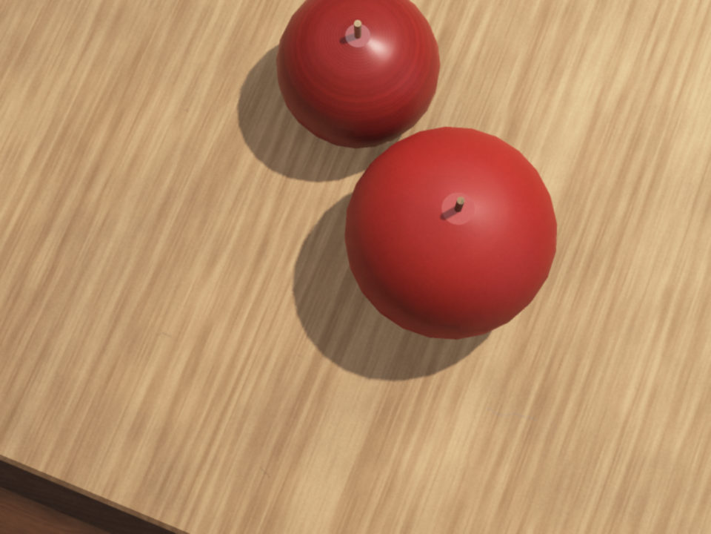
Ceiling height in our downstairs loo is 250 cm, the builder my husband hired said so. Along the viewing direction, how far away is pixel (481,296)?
37 cm.
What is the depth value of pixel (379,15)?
39 cm.
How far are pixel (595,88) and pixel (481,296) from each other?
12 cm.
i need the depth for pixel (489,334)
43 cm.
